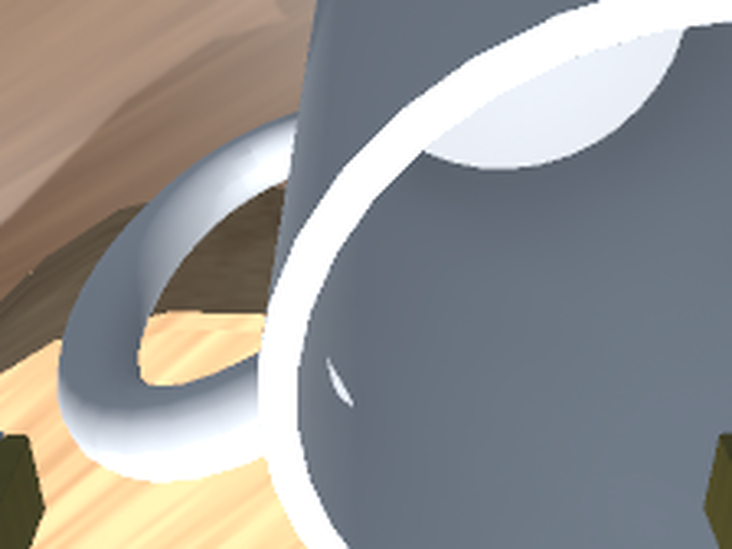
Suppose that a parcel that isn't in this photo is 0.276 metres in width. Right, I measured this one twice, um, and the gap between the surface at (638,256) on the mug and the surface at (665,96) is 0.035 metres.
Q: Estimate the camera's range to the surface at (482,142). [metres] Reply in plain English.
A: That's 0.164 metres.
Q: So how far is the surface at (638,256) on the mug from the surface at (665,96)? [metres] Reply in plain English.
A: I'll go with the given 0.035 metres.
